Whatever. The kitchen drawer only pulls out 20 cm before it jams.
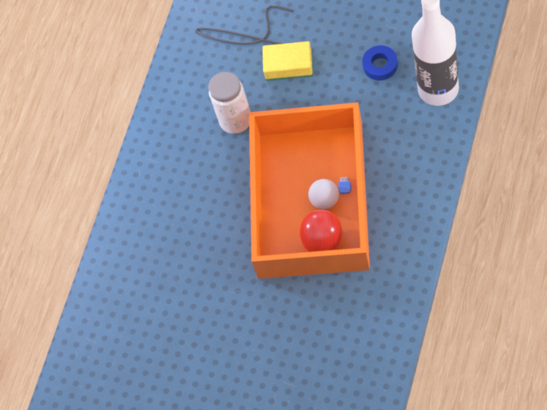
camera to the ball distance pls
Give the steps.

Real size ≈ 5.2 cm
Endpoints: (309, 194), (338, 194)
Size in the image = 338 - 309 = 29 px
Focal length ≈ 1550 px
Depth = focal length × real size / size in the image = 1550 × 5.2 / 29 = 277.9 cm
